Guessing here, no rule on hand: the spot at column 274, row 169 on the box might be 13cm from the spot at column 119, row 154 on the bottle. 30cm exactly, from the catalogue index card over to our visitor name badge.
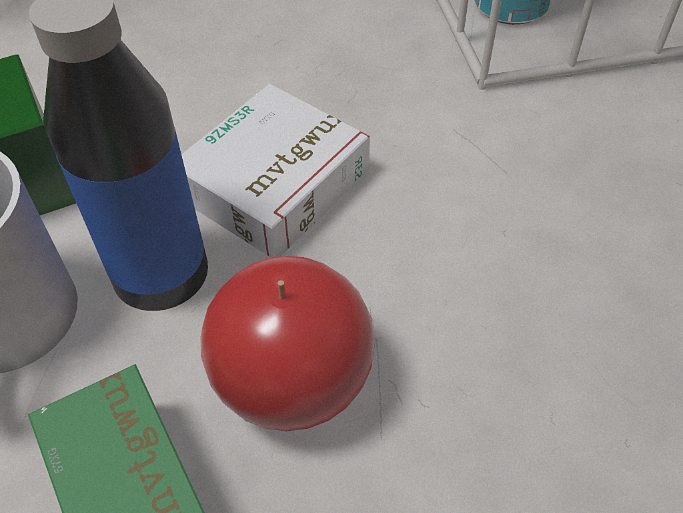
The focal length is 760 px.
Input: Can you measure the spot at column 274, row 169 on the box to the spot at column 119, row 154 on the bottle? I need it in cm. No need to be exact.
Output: 12cm.
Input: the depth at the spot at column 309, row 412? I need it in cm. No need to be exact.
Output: 31cm.
